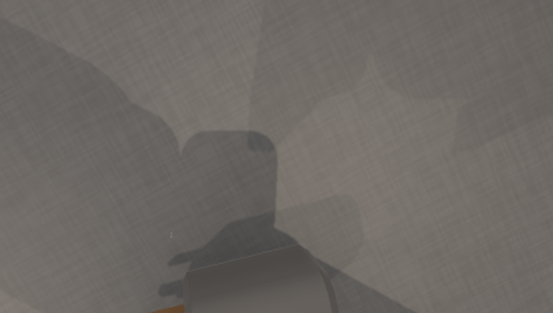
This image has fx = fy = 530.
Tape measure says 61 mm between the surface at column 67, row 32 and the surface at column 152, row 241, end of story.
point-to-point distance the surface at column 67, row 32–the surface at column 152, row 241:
61 mm
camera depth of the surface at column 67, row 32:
132 mm
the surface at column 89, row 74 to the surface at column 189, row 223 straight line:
49 mm
